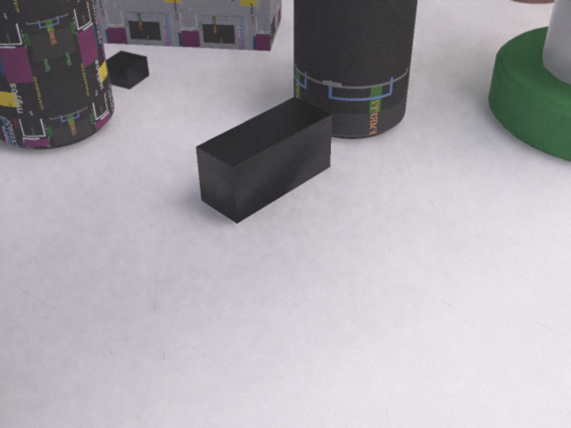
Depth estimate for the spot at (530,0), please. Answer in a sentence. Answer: The camera is separated from the spot at (530,0) by 618 mm.
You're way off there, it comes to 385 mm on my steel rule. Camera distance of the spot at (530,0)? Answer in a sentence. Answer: The depth of the spot at (530,0) is 385 mm.
